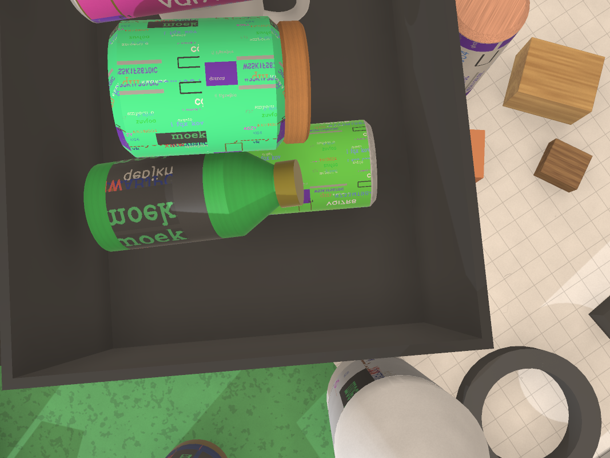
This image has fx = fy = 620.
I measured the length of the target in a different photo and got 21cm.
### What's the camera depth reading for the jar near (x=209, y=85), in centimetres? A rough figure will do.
Around 34cm.

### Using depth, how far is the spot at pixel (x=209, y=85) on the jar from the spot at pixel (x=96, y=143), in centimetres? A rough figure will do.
Around 20cm.

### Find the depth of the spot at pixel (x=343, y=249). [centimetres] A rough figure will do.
Around 50cm.

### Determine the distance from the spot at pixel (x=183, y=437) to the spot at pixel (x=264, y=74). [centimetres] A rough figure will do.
Around 30cm.

